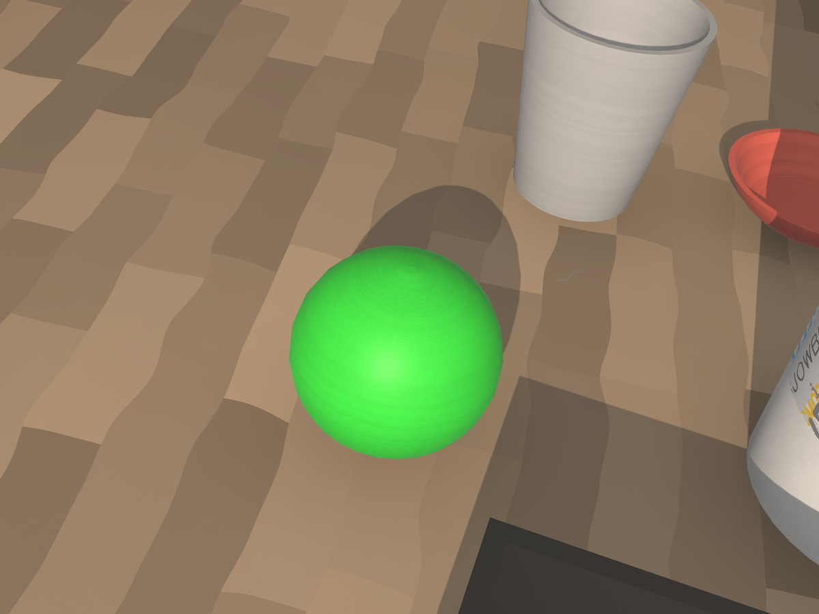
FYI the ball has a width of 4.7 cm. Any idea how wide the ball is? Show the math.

Physical size = 4.7 cm (your figure)
No estimate is needed, so the answer is 4.7 cm.
